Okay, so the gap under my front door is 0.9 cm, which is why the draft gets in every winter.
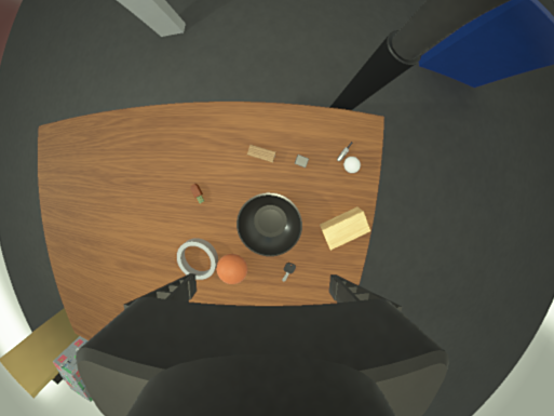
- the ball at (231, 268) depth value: 44.6 cm
